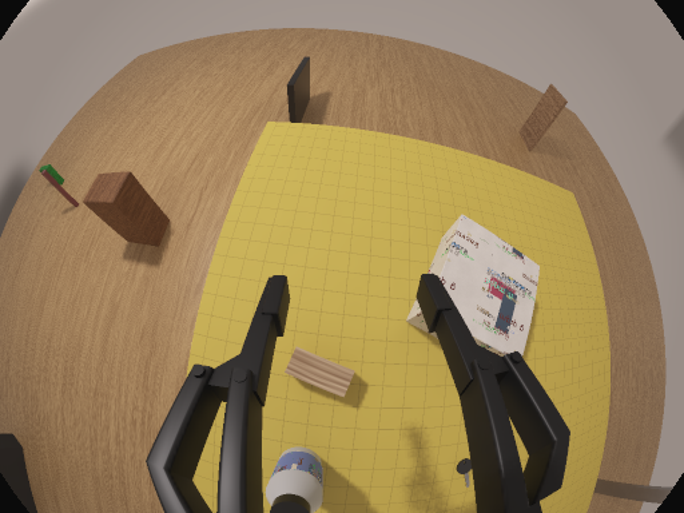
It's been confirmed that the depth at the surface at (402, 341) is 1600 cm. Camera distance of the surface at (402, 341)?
I think there's been a mix-up: it looks like 27.9 cm, not 1600 cm.
